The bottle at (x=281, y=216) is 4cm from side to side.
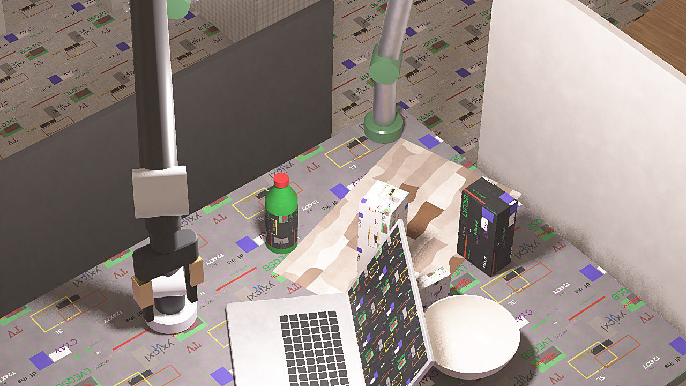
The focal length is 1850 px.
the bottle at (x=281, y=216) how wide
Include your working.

Physical size ≈ 4.0 cm (from the question)
There's nothing to calculate: the width is 4.0 cm.
